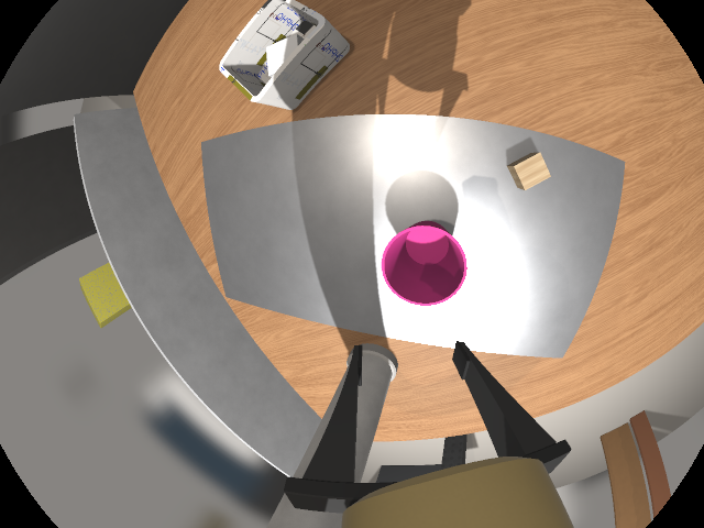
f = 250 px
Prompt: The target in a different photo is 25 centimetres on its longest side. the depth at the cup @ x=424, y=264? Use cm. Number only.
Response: 31

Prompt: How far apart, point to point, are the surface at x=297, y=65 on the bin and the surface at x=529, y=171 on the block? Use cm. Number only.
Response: 27.5

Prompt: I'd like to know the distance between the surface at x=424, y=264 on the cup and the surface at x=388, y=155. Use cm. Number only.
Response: 14.5

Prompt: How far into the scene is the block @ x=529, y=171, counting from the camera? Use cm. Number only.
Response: 20.1

